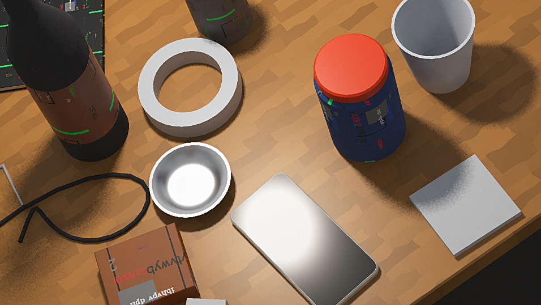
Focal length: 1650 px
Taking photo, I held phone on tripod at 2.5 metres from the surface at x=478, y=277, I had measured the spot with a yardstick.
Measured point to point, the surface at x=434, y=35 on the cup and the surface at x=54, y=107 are 0.4 metres apart.
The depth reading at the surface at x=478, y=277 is 2.5 metres.
